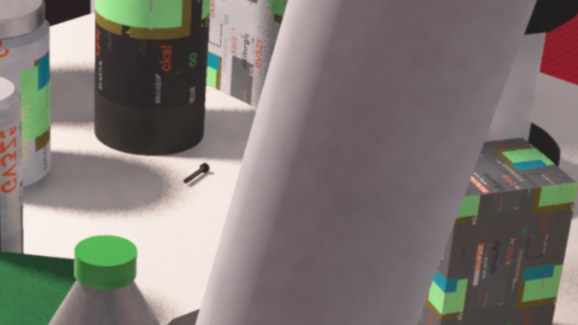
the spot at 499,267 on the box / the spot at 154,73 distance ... 35.3 centimeters
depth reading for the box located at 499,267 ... 86.3 centimeters
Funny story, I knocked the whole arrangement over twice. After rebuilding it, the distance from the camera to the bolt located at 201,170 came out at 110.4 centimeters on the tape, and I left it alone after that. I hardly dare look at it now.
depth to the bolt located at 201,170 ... 110.4 centimeters
